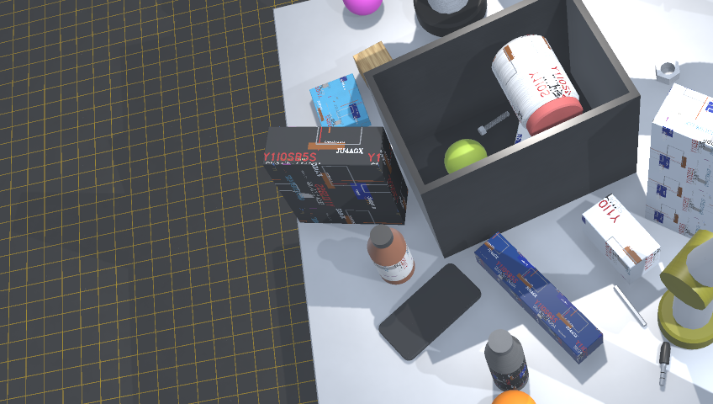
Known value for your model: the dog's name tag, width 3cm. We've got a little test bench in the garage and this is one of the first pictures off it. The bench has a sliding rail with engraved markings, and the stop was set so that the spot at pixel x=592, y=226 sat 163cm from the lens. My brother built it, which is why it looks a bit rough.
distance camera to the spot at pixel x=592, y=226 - 163cm
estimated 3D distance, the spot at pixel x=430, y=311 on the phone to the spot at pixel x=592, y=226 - 28cm
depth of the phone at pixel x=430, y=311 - 169cm
